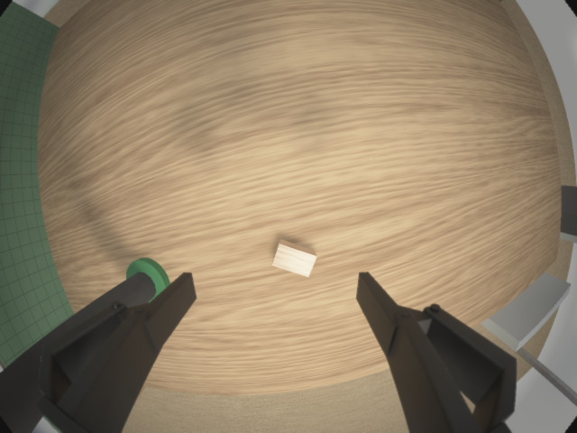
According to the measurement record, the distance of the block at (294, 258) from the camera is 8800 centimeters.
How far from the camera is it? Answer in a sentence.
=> About 28.7 centimeters, going by the photo. Is 8800 centimeters a typo?
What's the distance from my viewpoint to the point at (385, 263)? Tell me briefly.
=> 31.6 centimeters.
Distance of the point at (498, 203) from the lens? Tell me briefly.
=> Around 30.2 centimeters.
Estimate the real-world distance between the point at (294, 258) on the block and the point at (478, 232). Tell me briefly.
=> ~36.2 centimeters
